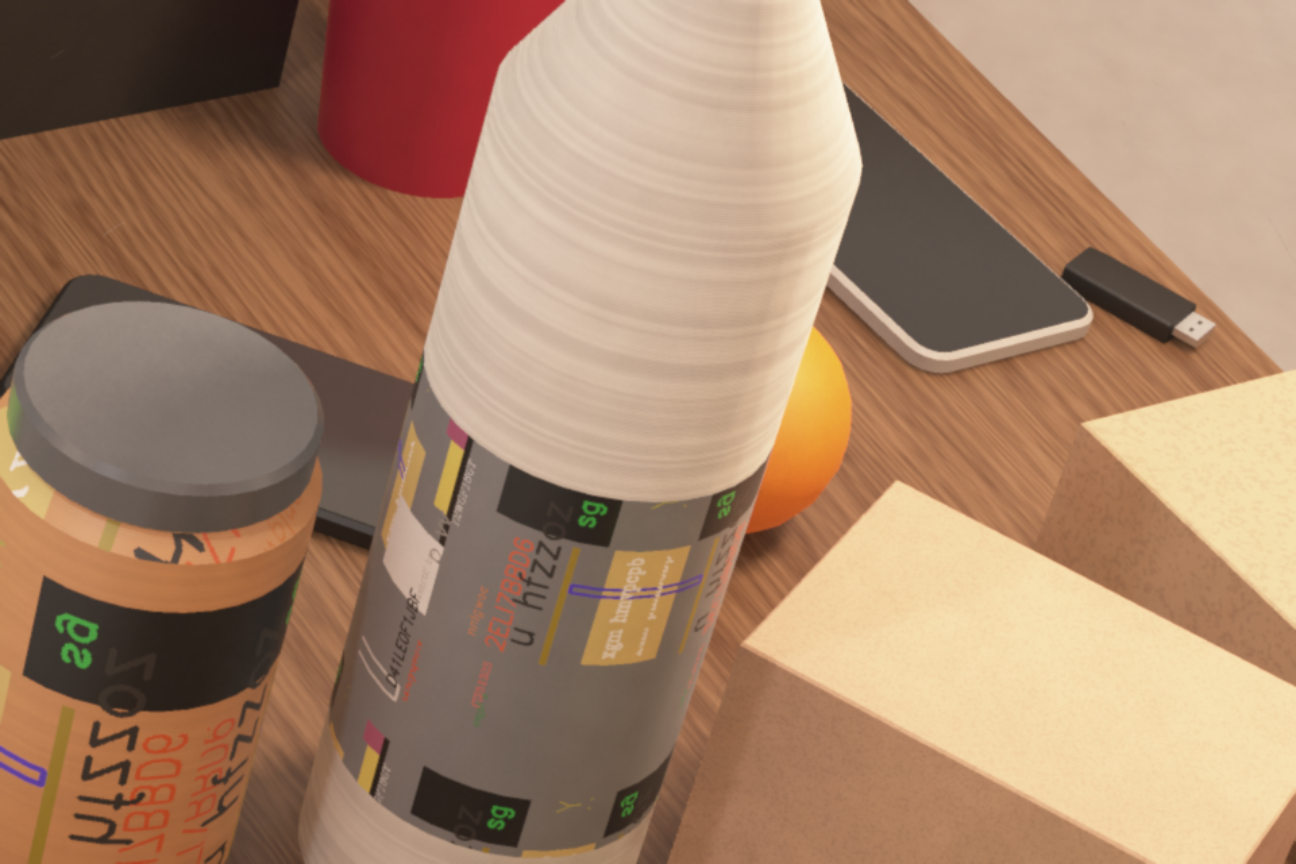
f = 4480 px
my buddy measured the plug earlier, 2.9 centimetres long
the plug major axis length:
2.9 centimetres
